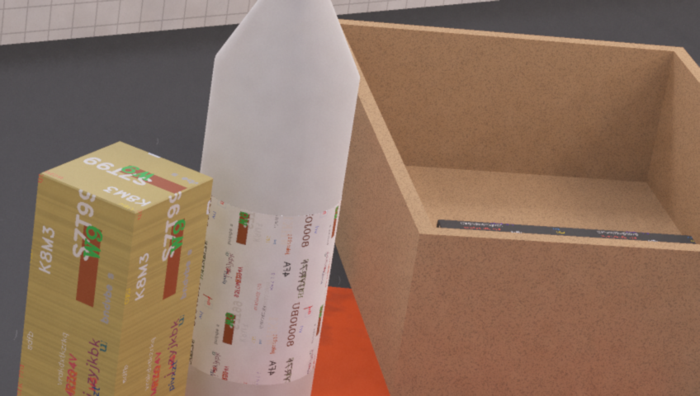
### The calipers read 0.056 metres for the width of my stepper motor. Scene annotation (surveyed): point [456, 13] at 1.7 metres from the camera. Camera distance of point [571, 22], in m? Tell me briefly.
1.72 m.

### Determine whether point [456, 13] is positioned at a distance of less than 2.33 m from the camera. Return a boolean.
true

